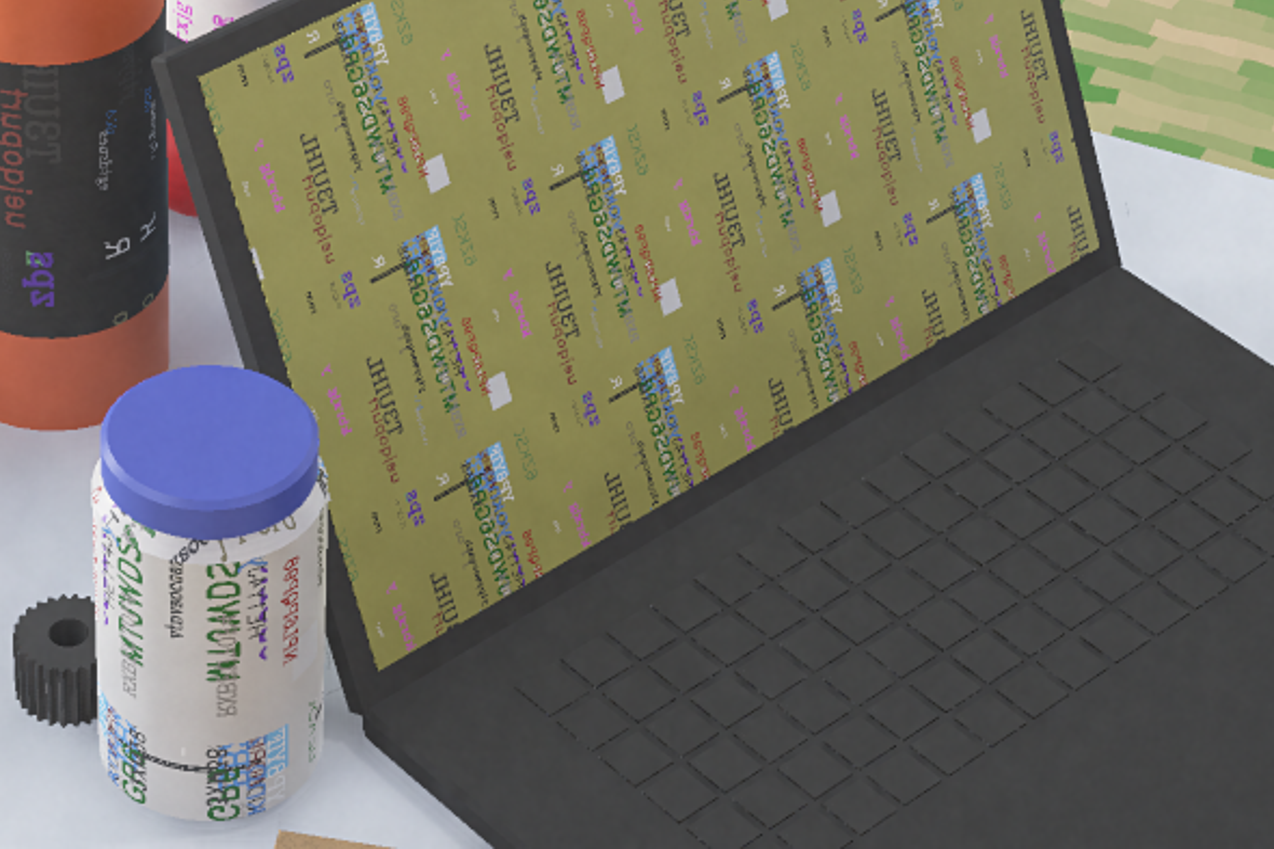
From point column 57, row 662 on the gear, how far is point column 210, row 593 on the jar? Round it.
10 centimeters.
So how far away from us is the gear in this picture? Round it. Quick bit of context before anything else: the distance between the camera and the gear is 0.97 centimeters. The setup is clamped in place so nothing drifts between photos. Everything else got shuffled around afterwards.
I think there's been a mix-up: it looks like 122 centimeters, not 0.97 centimeters.
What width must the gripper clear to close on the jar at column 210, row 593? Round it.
7 centimeters.
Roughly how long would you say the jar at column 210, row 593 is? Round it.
14 centimeters.
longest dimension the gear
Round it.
4 centimeters.
